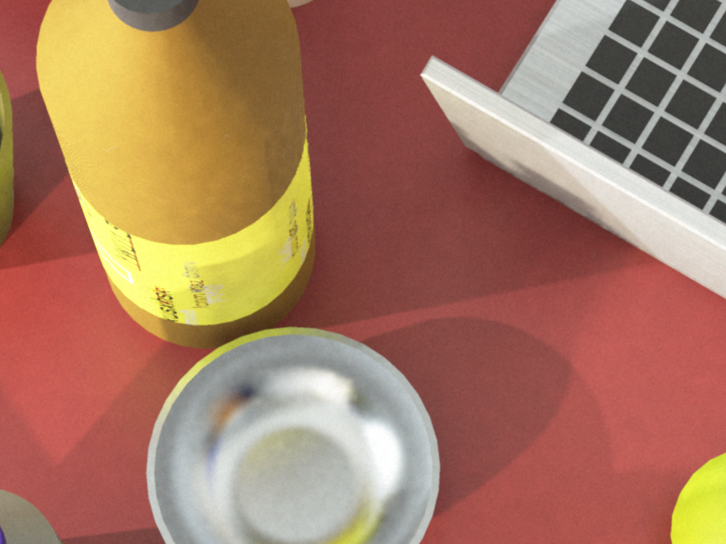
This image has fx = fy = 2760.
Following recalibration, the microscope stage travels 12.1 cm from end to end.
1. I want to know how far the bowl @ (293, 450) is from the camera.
It's 111.8 cm away.
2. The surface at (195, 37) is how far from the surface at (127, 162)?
Straight line: 5.8 cm.
